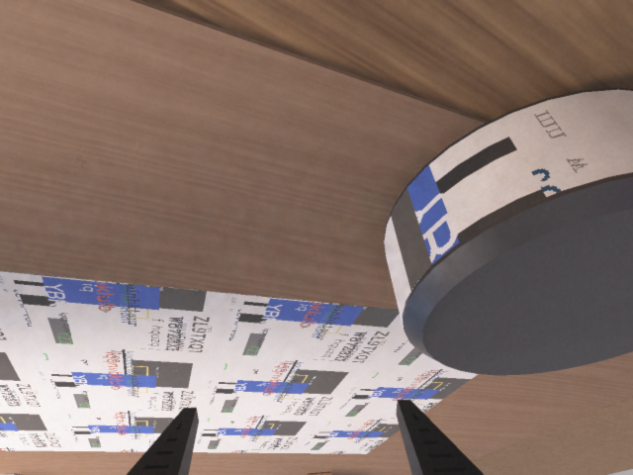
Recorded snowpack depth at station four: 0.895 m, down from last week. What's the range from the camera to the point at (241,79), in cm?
about 9.1 centimetres
